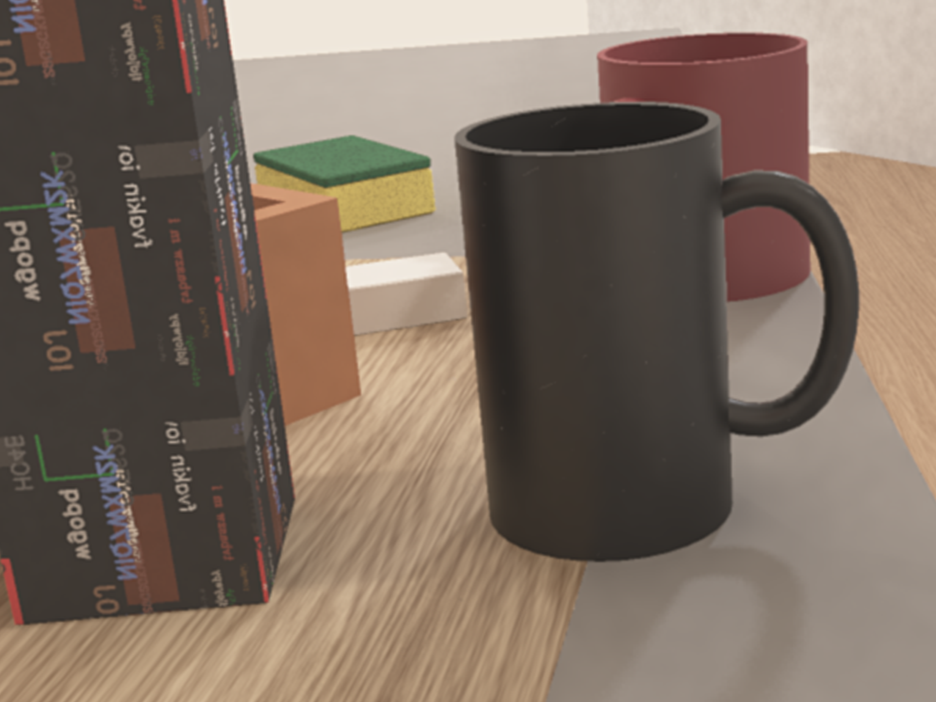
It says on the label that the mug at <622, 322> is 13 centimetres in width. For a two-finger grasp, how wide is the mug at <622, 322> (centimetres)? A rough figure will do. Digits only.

13

